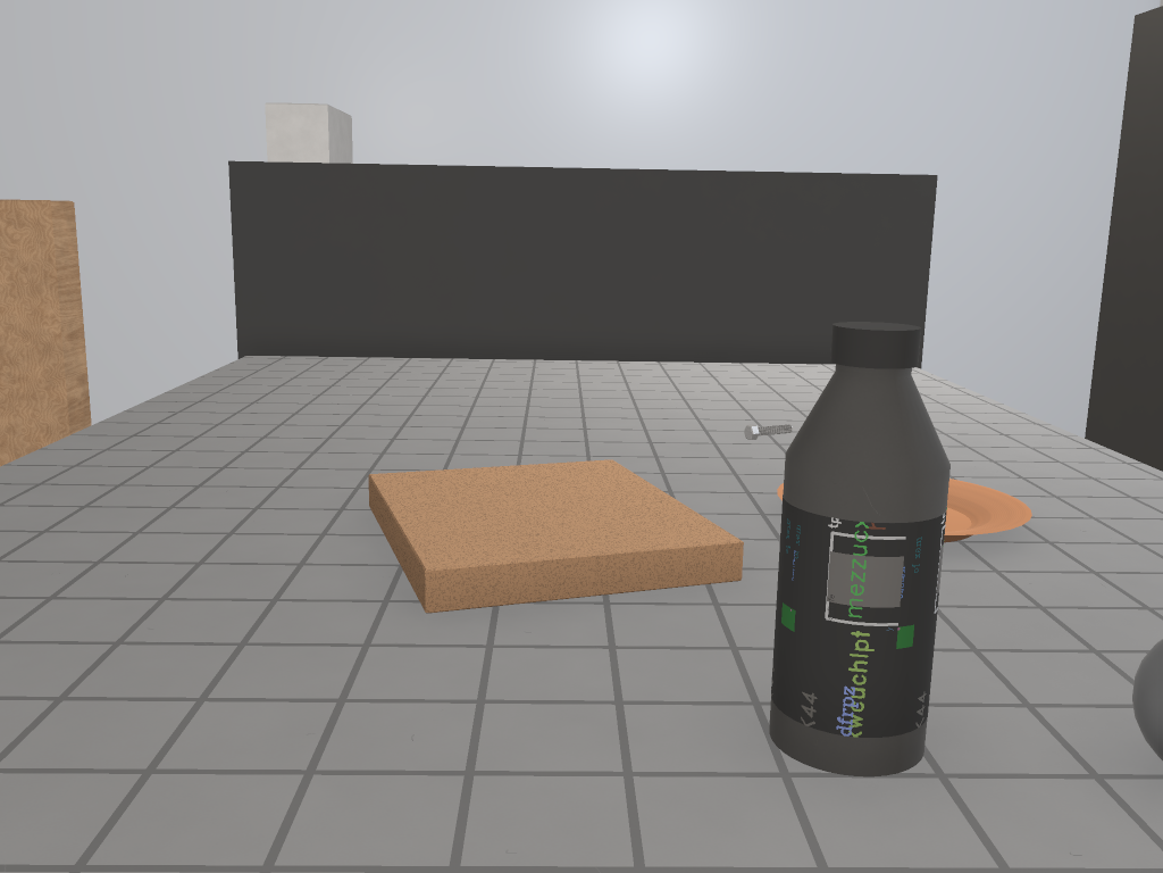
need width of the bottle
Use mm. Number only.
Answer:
55
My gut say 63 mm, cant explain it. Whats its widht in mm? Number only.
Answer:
55
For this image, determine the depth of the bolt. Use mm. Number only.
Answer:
944
